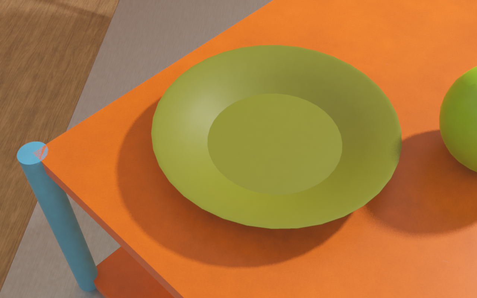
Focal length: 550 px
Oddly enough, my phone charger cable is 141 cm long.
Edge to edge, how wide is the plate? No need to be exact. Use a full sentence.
The true width of the plate is 15 cm.
